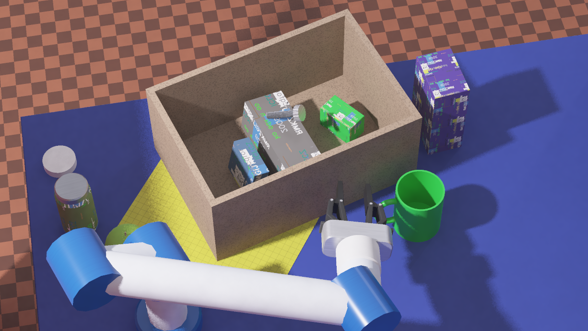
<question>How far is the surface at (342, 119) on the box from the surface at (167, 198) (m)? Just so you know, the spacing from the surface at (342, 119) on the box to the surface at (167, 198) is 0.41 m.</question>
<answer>No need to estimate: it's 0.41 m.</answer>
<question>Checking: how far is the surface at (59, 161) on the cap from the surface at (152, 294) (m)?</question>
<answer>0.64 m</answer>
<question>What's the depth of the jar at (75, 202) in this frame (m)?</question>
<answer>That's 2.86 m.</answer>
